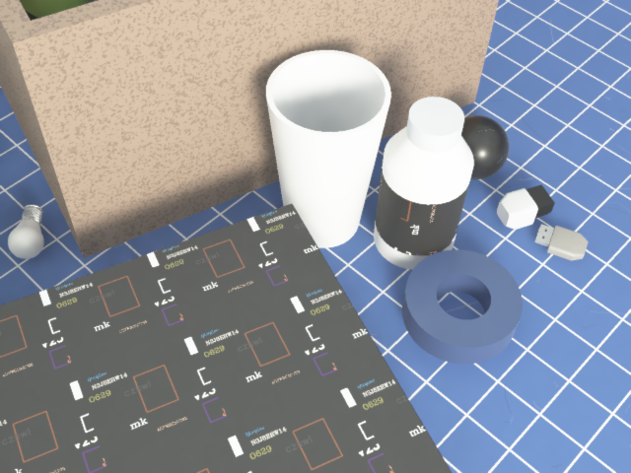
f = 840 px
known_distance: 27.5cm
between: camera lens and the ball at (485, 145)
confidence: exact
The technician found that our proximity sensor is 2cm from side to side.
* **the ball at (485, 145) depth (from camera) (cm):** 27.5
